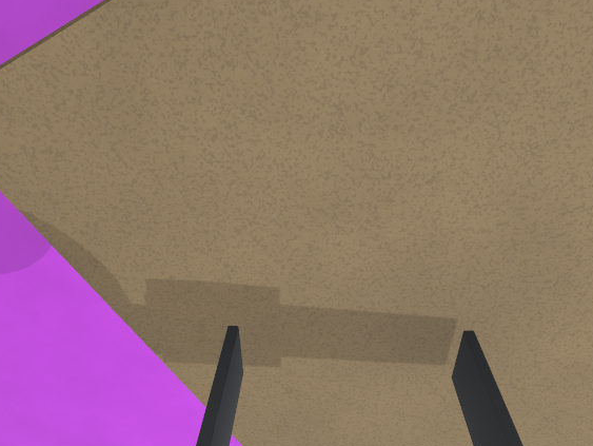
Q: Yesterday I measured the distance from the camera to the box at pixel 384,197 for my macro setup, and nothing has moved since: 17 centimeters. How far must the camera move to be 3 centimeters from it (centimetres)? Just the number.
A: 14
